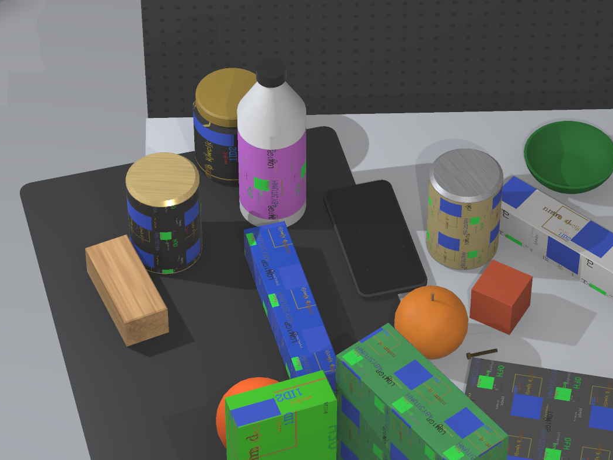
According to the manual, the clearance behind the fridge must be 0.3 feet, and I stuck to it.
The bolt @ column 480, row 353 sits 8.9 feet from the camera.
